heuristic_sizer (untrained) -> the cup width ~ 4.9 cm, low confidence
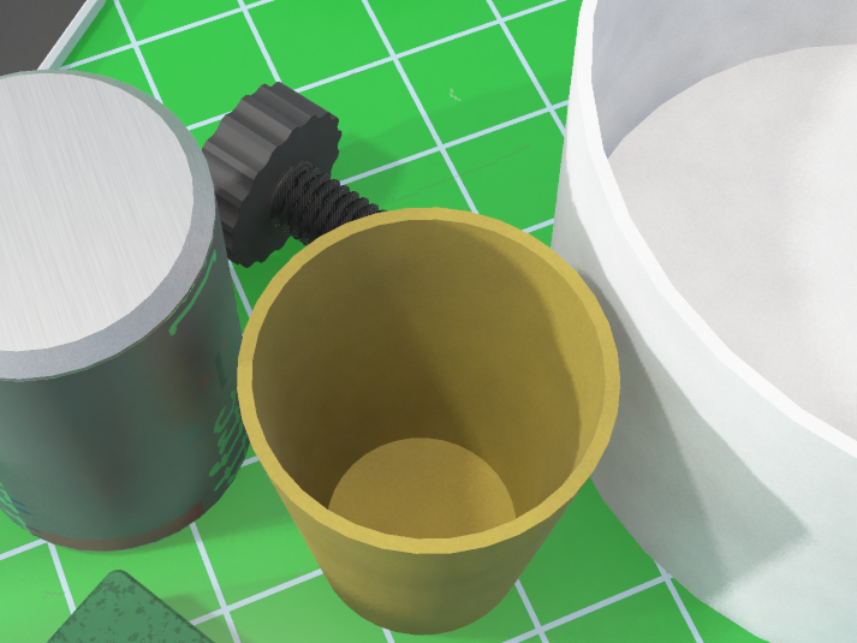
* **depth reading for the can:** 30.9 cm
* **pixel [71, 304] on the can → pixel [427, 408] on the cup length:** 11.8 cm
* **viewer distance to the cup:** 39.8 cm
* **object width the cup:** 7.6 cm
